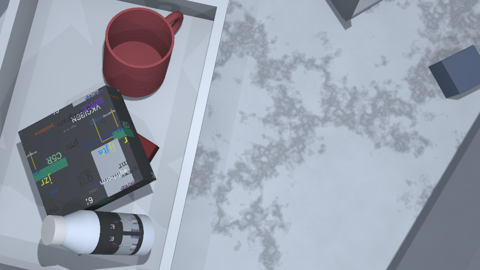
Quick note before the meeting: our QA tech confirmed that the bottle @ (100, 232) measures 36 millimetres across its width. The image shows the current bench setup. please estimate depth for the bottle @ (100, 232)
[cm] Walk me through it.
True size ≈ 3.6 cm (from the question)
Edges: (96, 253), (99, 211)
Size in the image = √((99 - 96)² + (253 - 211)²) = 42 px
Focal length ≈ 640 px
Distance from the camera = focal length × true size / size in the image = 640 × 3.6 / 42 = 54.9 cm
